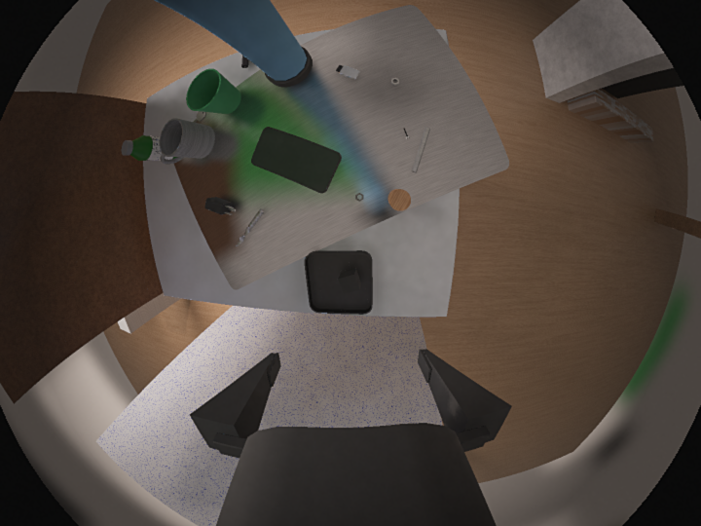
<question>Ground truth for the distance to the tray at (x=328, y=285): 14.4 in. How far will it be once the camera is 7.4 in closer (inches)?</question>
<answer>7 in</answer>
